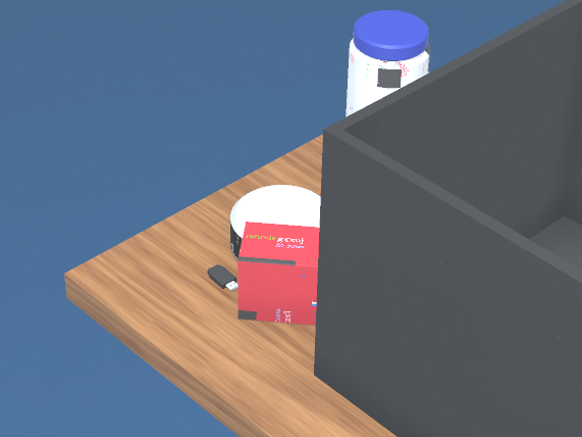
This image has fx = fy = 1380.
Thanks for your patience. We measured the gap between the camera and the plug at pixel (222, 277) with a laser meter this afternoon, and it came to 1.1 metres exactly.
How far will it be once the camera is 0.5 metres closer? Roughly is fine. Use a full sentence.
That comes to 0.6 metres.
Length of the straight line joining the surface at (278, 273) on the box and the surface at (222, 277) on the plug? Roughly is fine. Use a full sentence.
A straight line from the surface at (278, 273) on the box to the surface at (222, 277) on the plug would be 0.08 metres long.
